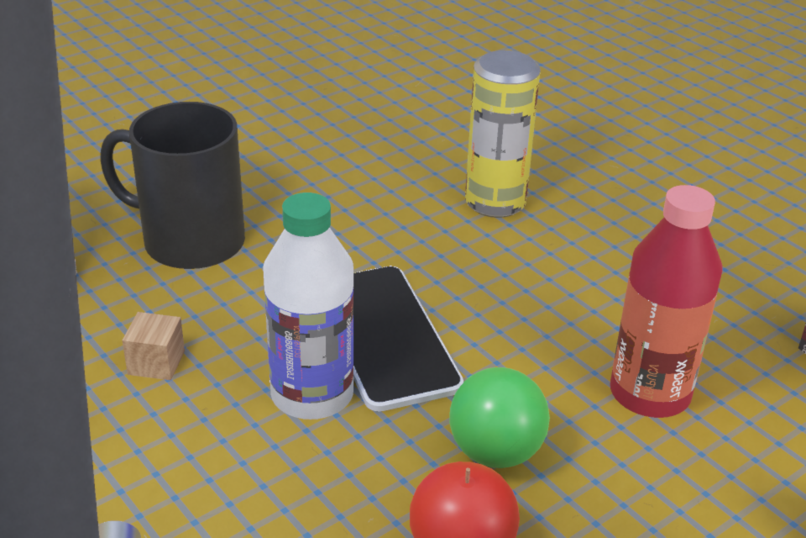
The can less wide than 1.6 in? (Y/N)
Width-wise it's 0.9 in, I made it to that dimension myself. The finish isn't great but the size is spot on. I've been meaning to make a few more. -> Y.
